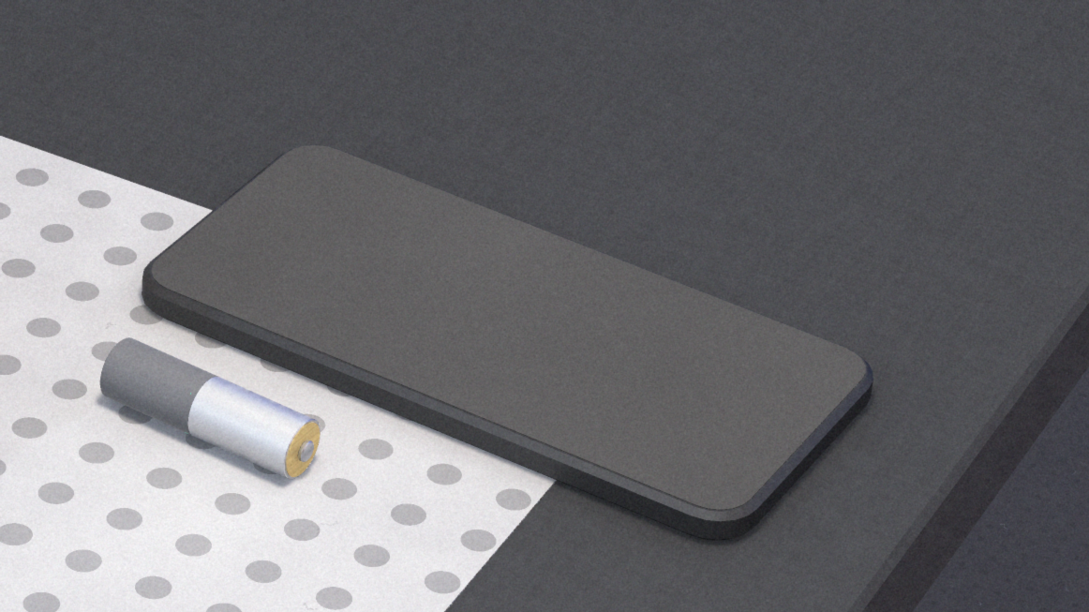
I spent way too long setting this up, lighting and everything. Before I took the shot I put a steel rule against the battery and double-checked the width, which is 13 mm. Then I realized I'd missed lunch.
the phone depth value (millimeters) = 960
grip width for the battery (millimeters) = 13
